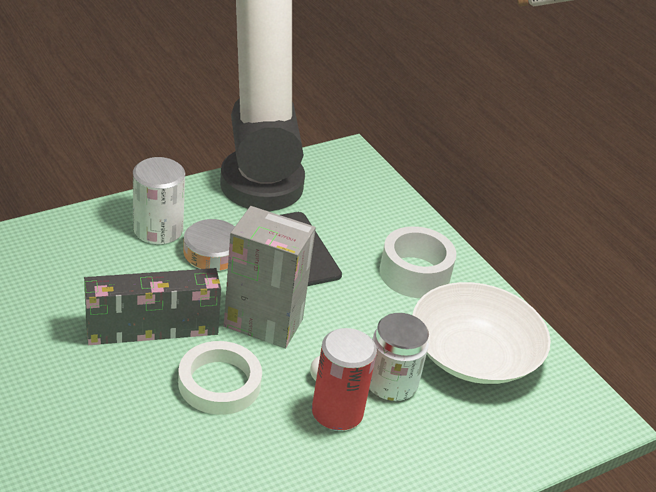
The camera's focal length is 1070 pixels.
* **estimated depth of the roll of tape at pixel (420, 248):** 1.58 m.
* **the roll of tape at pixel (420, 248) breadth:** 0.1 m.
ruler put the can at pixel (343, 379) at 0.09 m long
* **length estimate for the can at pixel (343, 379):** 0.09 m.
